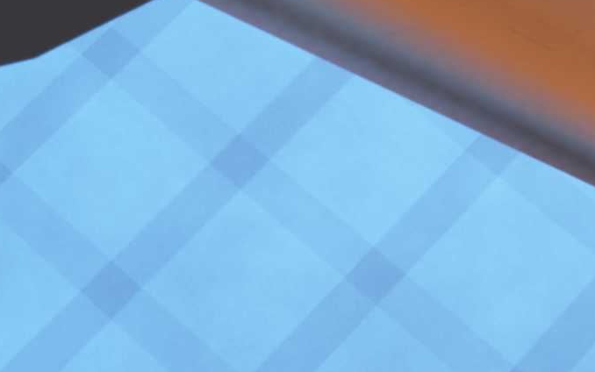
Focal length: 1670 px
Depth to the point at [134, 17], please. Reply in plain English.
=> Approximately 50.9 centimeters.
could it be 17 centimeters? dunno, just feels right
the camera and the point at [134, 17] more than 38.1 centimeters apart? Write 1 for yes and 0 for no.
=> 1
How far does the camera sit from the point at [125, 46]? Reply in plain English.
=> 50.5 centimeters.
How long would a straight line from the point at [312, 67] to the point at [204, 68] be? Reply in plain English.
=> ~3.2 centimeters
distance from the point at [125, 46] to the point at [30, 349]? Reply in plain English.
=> It comes to 9.7 centimeters.
